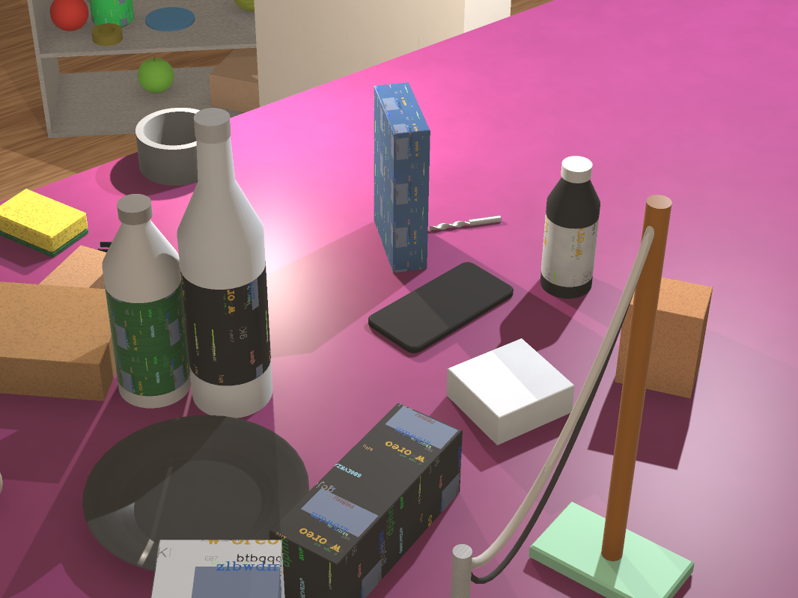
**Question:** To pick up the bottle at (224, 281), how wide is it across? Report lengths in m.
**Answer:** roughly 0.08 m

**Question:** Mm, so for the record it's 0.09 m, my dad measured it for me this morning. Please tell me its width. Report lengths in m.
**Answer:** 0.09 m

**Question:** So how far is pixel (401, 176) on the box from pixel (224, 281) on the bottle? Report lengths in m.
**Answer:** roughly 0.34 m

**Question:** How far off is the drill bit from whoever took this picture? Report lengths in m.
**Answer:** roughly 1.99 m

